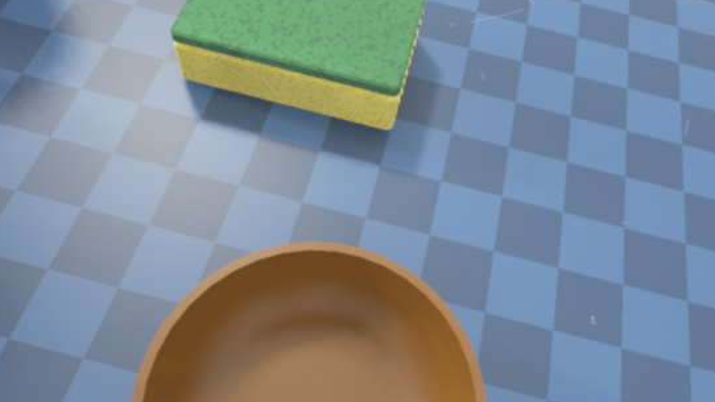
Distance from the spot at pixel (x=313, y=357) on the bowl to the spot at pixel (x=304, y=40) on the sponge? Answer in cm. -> Close to 12.3 centimetres.
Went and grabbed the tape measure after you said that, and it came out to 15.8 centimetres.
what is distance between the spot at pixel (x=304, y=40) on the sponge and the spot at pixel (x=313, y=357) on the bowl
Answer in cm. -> 15.8 centimetres
